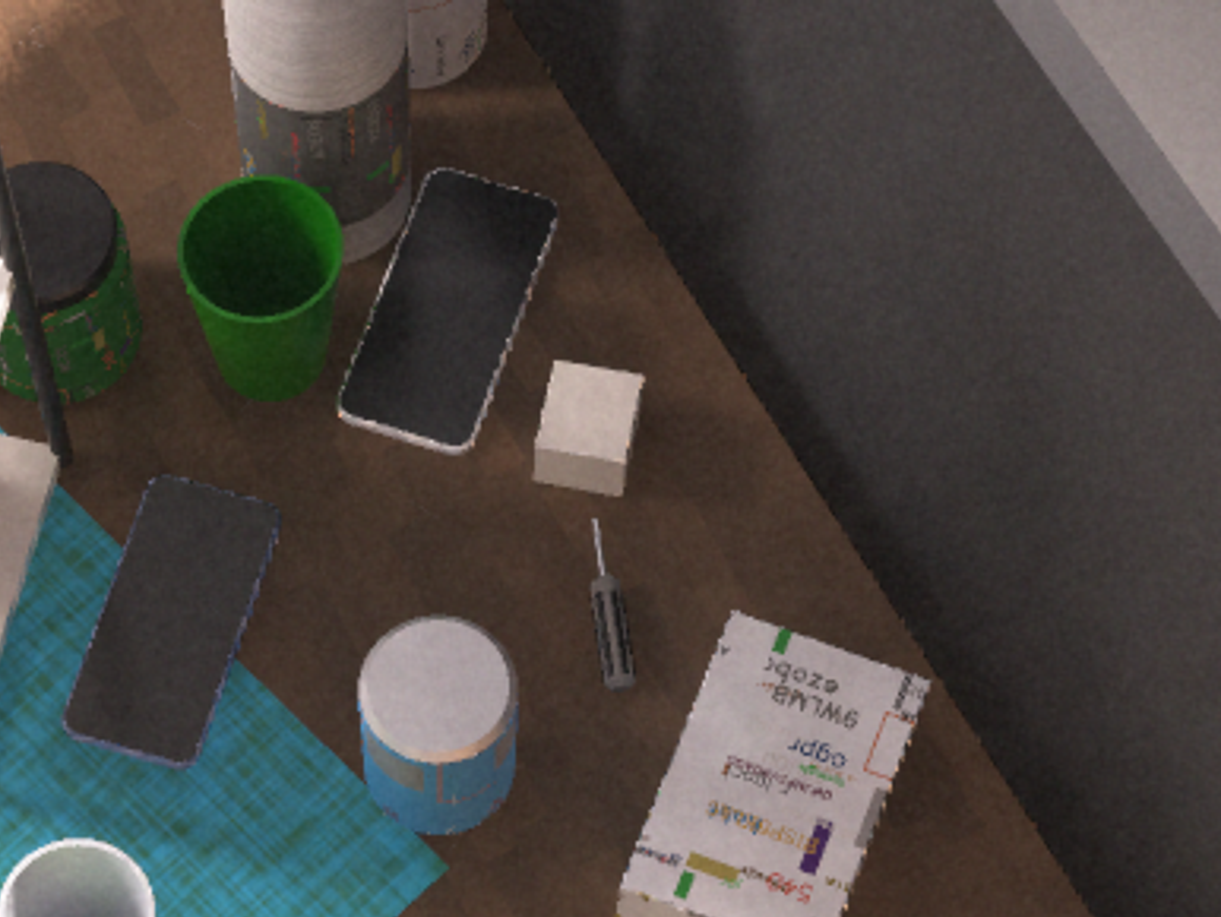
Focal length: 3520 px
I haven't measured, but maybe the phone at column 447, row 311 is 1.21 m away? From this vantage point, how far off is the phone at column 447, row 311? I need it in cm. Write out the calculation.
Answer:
True size ≈ 7.3 cm
Edge pixels: (383, 285), (513, 335)
Size in pixels = √((513 - 383)² + (335 - 285)²) = 139 px
Distance from the camera = focal length · true size / size in pixels = 3520 · 7.3 / 139 = 184.9 cm
